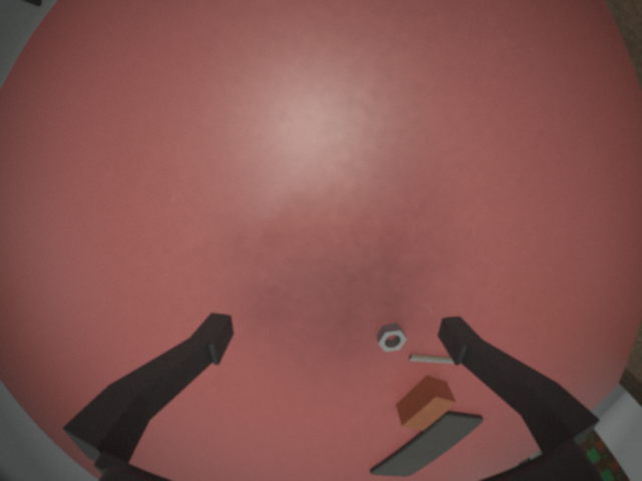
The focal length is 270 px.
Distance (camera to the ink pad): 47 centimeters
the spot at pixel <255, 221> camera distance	17 centimeters.
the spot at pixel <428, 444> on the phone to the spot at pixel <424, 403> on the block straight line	12.6 centimeters.
